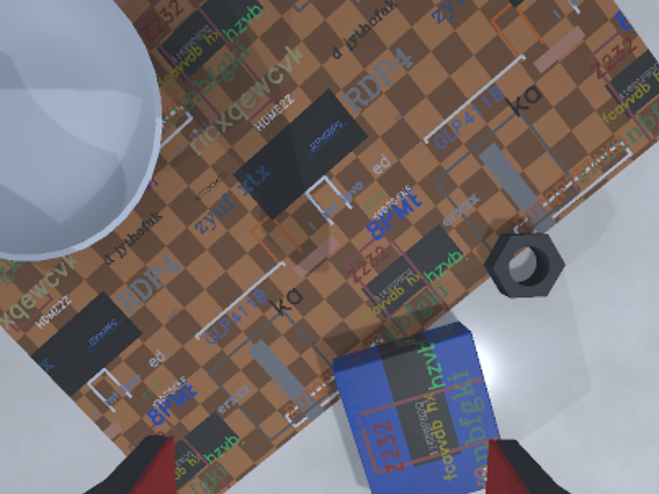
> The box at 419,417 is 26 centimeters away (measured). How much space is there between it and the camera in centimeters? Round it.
26
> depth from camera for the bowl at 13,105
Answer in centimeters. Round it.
28
